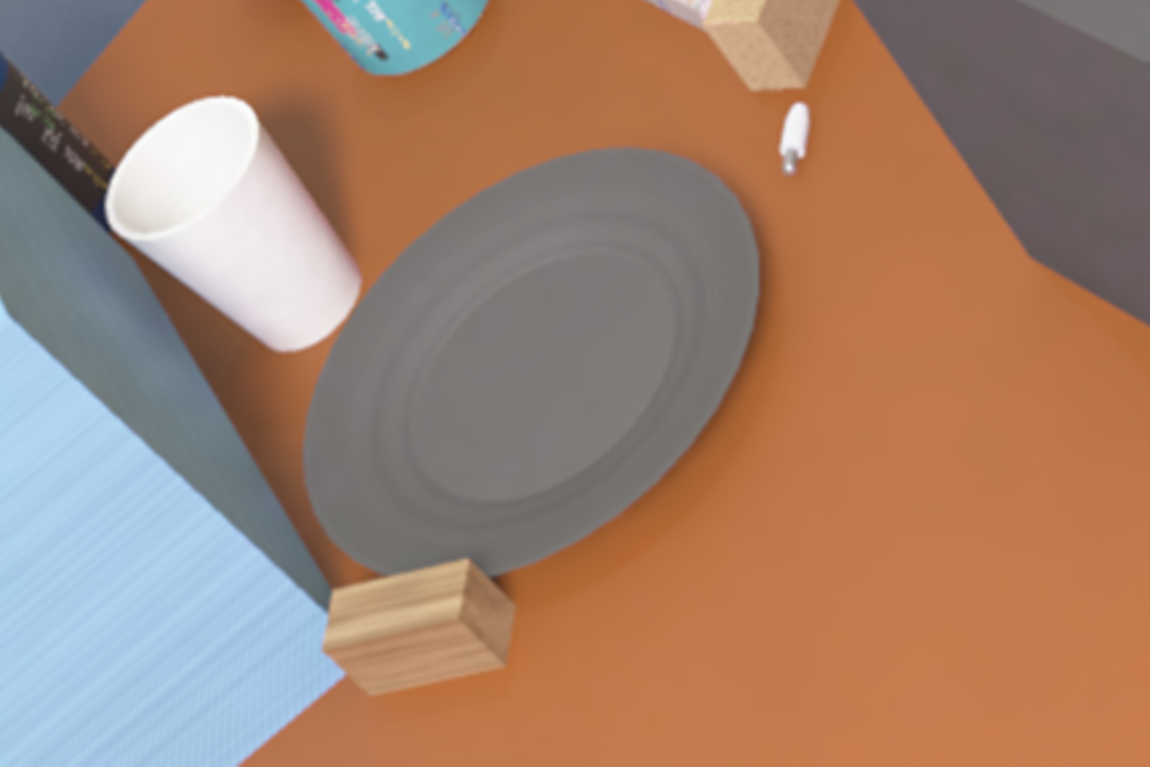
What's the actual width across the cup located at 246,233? 6.2 cm
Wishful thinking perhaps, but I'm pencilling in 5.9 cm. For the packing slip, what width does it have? Roughly 6.2 cm.
